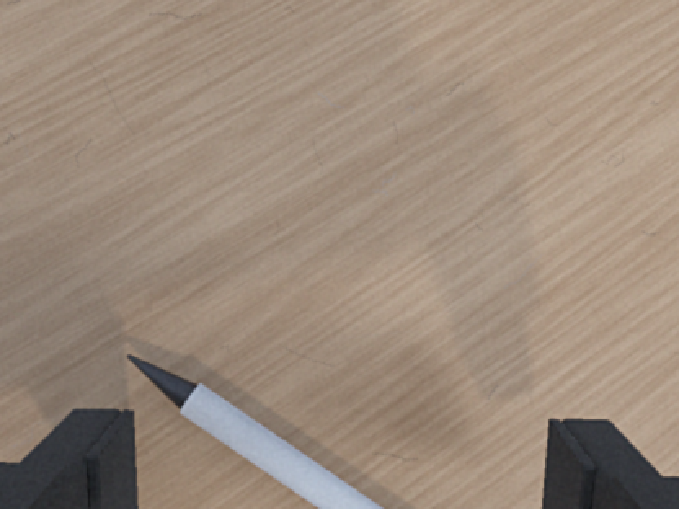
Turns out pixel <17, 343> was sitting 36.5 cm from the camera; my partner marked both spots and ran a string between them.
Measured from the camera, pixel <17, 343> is 36.5 cm away.
